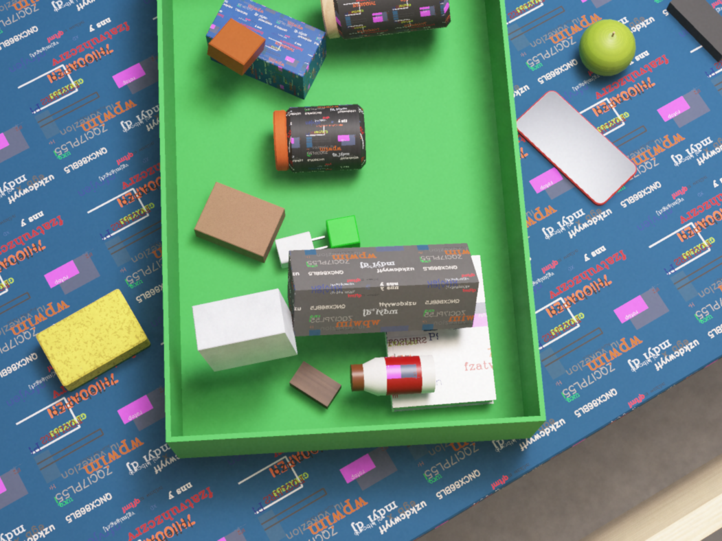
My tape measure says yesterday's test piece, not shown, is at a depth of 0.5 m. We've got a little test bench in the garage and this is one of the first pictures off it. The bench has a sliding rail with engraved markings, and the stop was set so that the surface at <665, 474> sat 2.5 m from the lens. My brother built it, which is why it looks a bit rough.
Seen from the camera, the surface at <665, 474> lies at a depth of 2.5 m.
